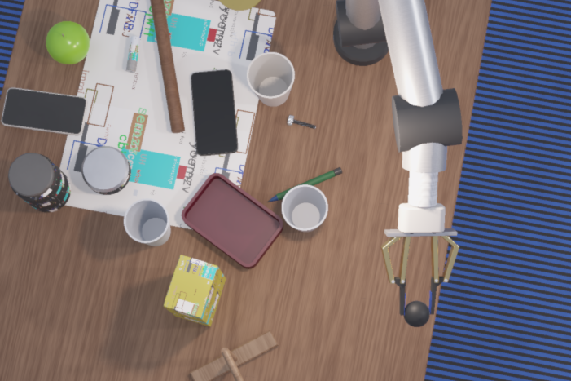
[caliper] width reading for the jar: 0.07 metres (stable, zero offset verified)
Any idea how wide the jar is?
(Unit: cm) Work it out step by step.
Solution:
True size = 7.0 cm (as stated)
No estimate is needed, so the answer is 7.0 cm.
